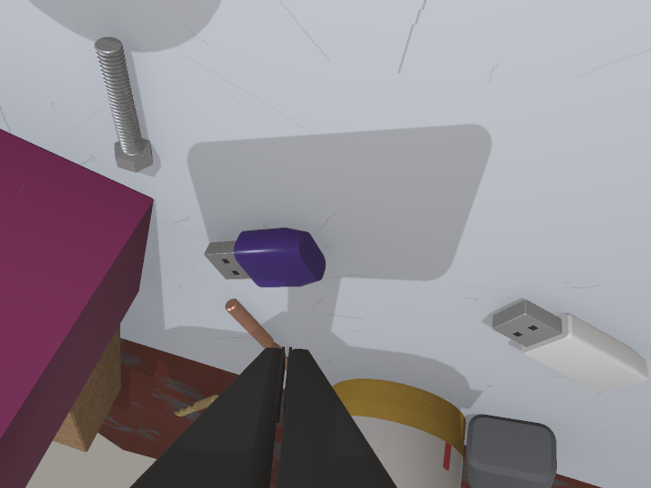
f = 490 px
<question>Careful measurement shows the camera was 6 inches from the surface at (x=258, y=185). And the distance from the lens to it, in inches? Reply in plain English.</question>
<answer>Measured from the camera, the surface at (x=258, y=185) is 6 inches away.</answer>
